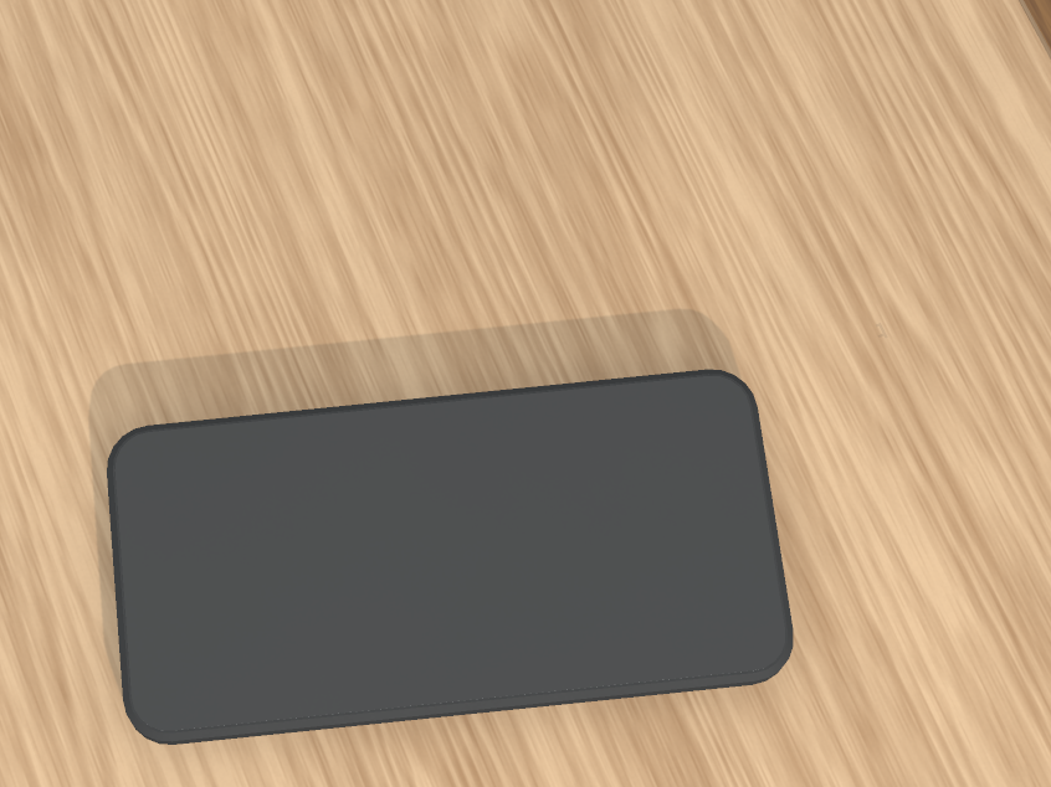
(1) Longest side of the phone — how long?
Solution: 5.6 inches
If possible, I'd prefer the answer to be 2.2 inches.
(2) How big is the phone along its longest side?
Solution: 5.6 inches
